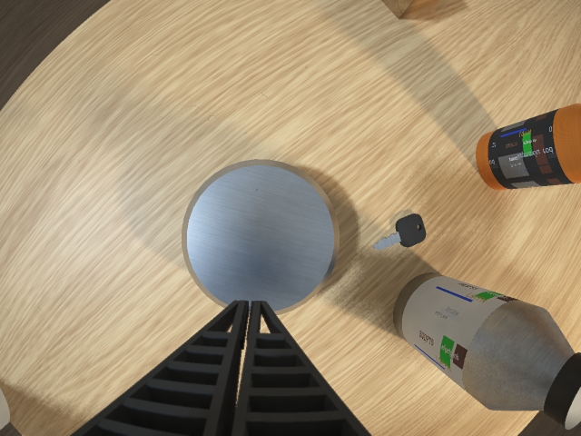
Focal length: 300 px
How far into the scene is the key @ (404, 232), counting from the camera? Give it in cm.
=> 19.3
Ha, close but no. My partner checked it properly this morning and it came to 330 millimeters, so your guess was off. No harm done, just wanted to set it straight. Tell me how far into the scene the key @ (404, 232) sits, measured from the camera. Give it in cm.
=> 33
